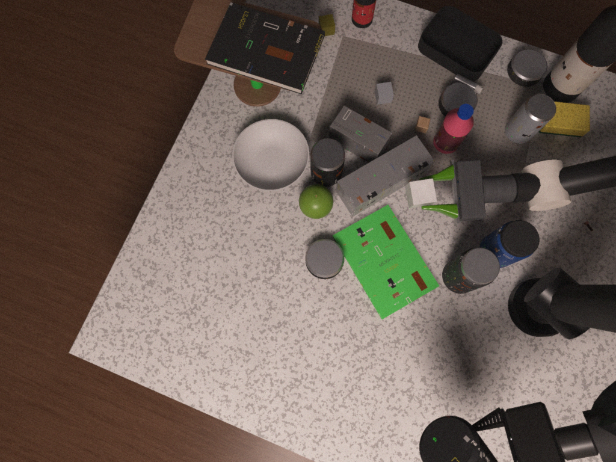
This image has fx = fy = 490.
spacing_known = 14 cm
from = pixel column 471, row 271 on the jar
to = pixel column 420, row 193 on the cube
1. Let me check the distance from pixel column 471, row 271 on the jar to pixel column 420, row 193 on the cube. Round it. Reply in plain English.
Pixel column 471, row 271 on the jar and pixel column 420, row 193 on the cube are 14 cm apart.
